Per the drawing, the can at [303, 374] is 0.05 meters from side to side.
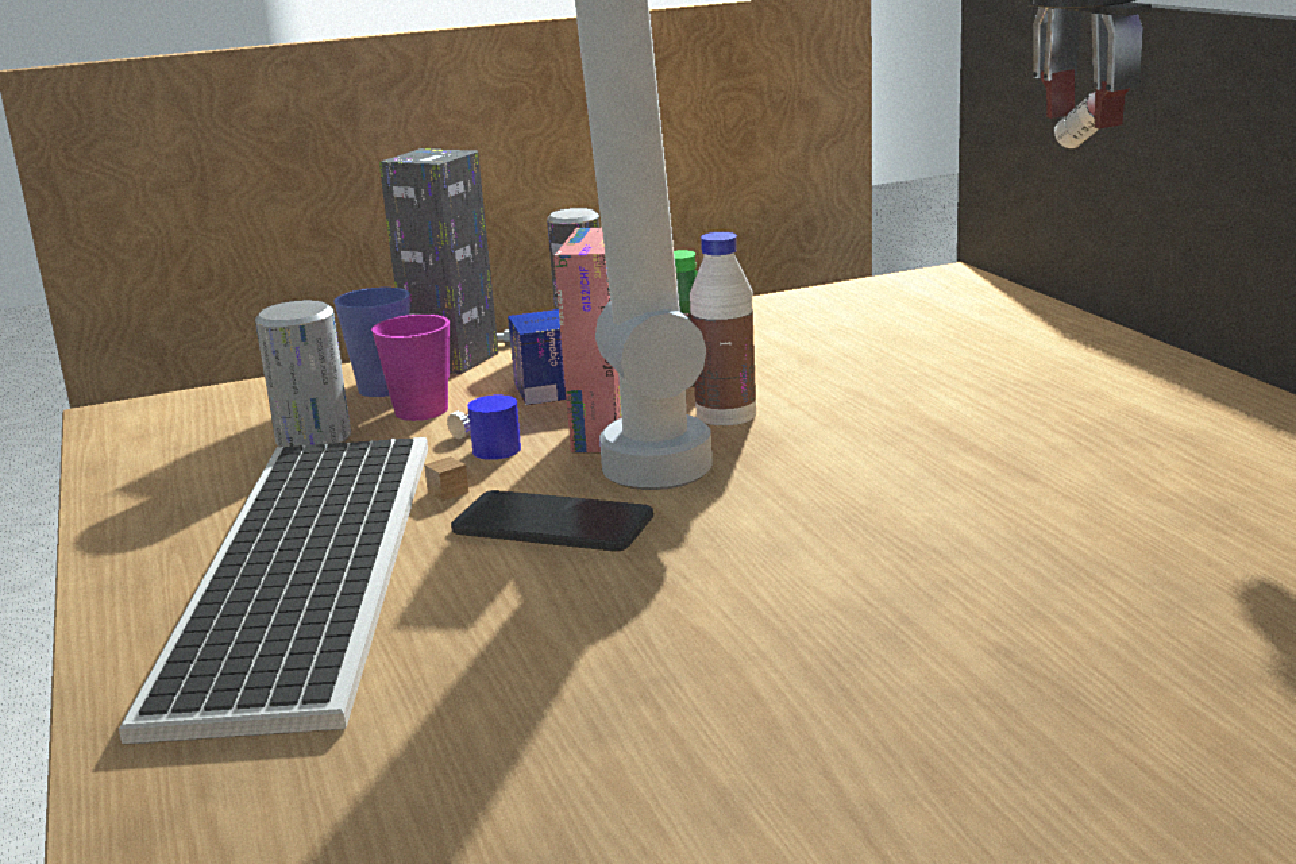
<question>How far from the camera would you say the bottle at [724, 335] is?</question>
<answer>0.96 meters</answer>
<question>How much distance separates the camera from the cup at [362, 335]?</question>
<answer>1.06 meters</answer>
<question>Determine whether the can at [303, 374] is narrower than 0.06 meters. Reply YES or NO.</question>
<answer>YES</answer>
